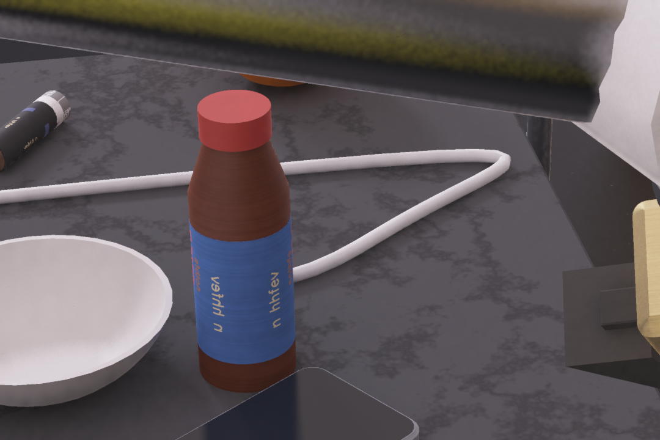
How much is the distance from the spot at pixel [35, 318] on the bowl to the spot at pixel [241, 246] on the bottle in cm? 13.2 cm
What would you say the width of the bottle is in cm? 4.2 cm
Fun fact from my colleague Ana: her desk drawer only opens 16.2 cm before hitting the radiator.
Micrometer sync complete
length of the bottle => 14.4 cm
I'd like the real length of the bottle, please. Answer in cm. 14.4 cm
